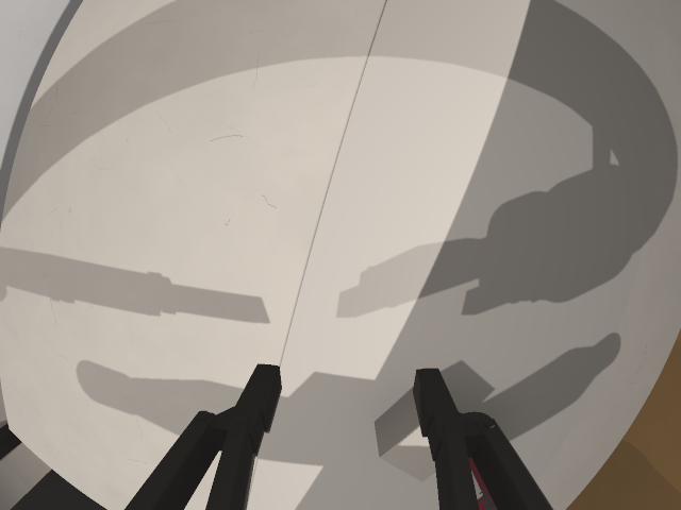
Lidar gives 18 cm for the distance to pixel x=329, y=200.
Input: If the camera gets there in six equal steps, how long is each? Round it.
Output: 3 cm
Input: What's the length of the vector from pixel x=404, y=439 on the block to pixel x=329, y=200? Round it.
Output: 14 cm
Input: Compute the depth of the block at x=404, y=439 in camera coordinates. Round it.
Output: 16 cm
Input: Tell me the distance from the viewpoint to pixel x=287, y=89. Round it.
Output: 17 cm
